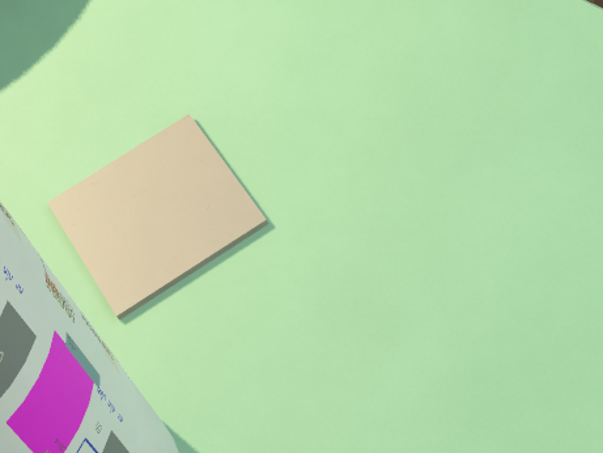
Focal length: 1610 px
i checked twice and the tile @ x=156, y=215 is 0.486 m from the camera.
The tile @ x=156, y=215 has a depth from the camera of 0.486 m.
